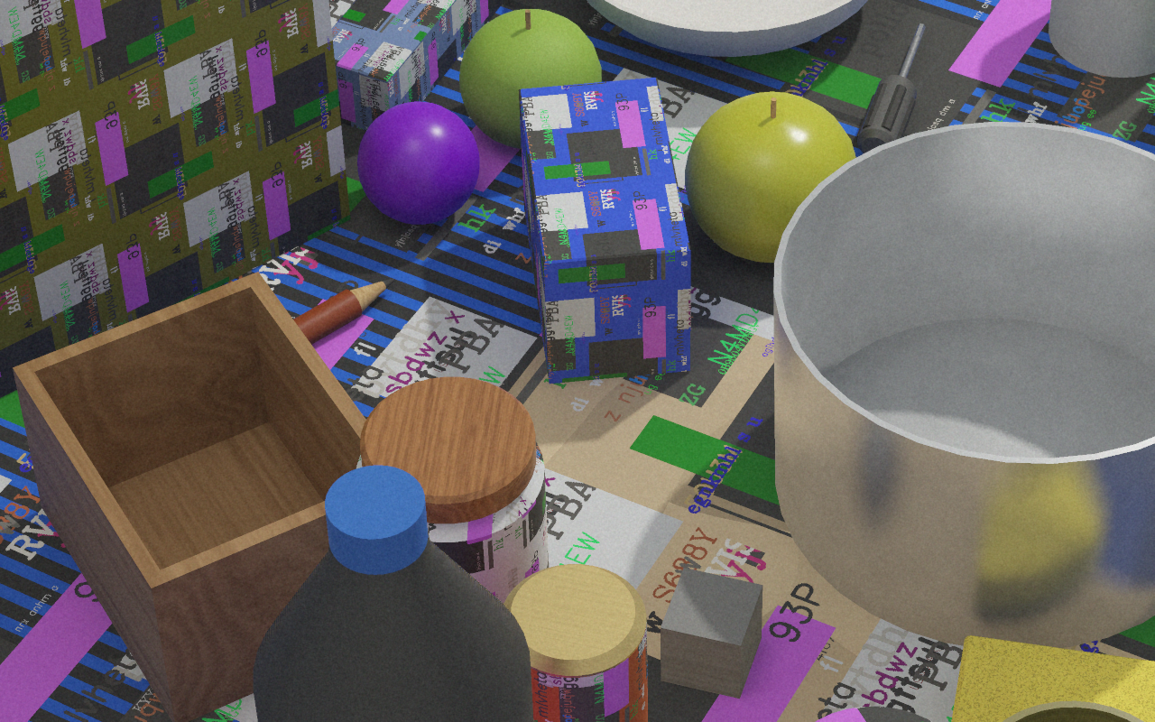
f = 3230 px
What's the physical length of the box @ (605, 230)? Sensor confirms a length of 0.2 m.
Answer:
0.2 m
